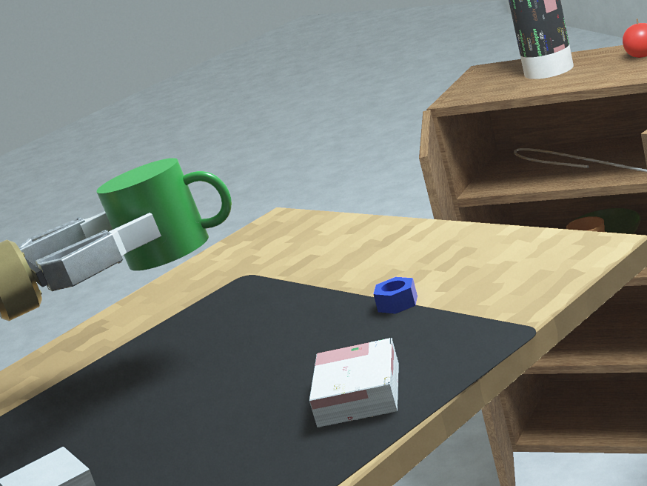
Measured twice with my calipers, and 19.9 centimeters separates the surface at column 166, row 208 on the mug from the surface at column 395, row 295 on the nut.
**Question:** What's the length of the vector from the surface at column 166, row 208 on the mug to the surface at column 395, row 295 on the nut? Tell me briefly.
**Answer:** Using the given value, 19.9 centimeters.

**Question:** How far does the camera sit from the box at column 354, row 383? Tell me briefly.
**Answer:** The depth is 91.2 centimeters.

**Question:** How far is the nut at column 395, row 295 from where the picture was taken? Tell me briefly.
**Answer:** 105.4 centimeters.

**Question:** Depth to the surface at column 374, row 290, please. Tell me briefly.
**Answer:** The camera is 111.9 centimeters from the surface at column 374, row 290.

